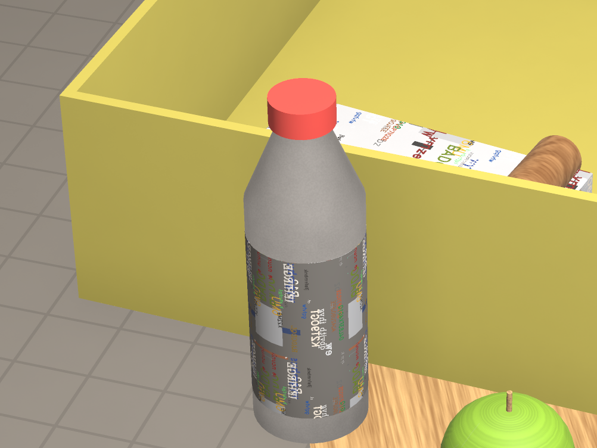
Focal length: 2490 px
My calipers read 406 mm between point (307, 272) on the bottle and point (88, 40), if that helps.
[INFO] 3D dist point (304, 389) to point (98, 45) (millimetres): 386
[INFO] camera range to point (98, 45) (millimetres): 1455
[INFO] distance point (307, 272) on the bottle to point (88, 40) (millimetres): 406
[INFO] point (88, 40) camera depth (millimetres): 1460
